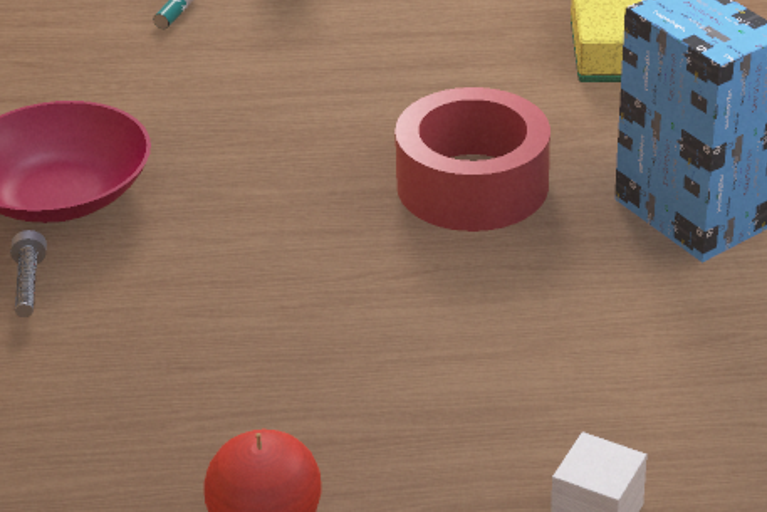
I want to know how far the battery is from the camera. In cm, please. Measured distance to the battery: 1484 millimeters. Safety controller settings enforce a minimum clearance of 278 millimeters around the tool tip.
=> 148.4 centimetres
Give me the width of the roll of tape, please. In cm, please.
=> 10.4 centimetres
